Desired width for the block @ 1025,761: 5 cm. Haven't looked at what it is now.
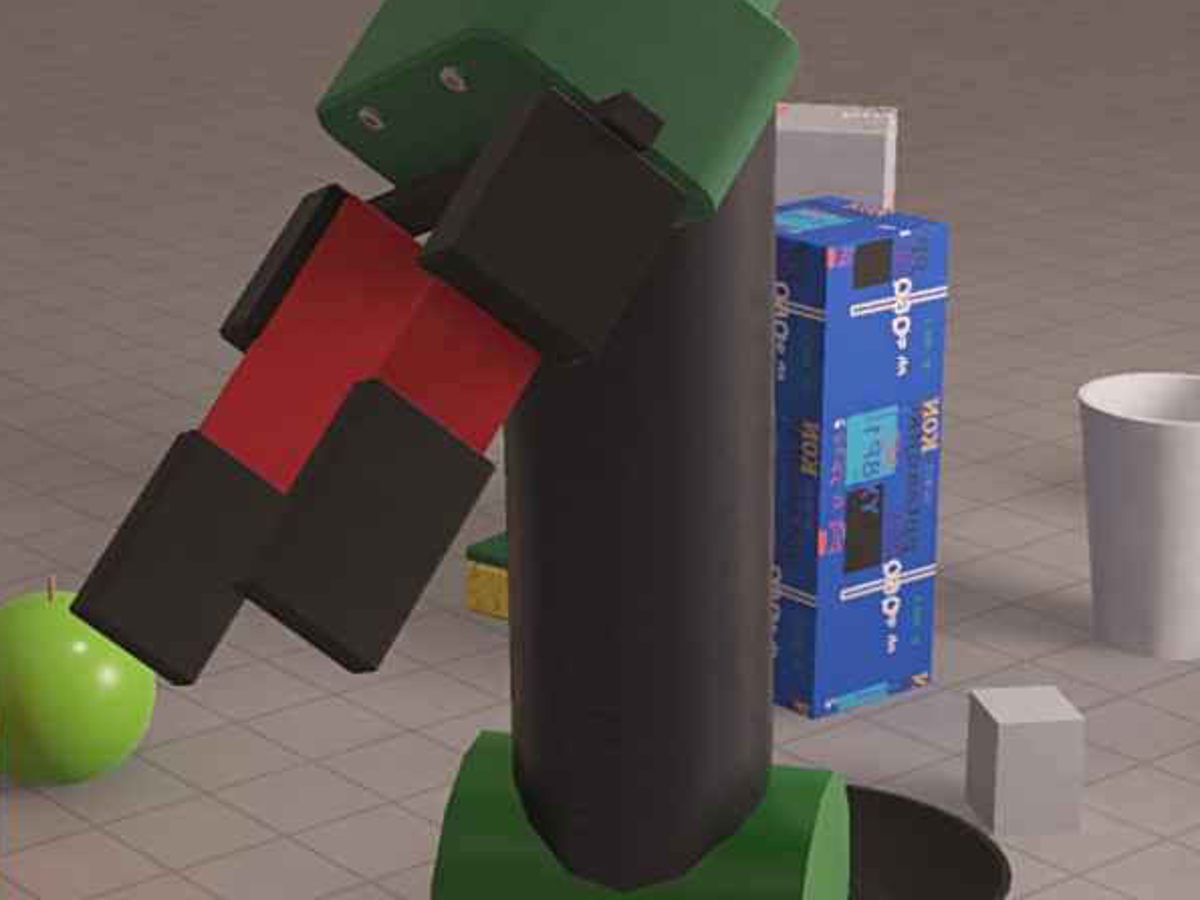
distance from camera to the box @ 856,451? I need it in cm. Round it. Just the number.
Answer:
127
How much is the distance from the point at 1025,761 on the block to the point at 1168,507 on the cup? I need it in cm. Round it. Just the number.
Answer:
20
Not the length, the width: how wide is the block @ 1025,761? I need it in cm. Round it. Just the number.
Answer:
4
